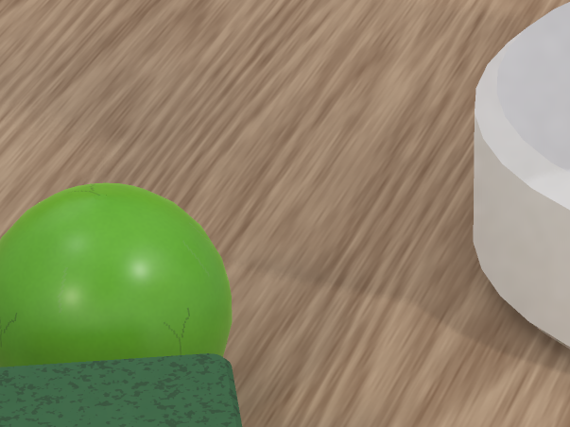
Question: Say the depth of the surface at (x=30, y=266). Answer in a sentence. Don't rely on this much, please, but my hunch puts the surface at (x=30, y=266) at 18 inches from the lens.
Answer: It's roughly 21.2 inches from the lens.

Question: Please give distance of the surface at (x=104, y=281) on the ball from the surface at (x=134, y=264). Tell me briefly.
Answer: Straight line: 0.2 inches.

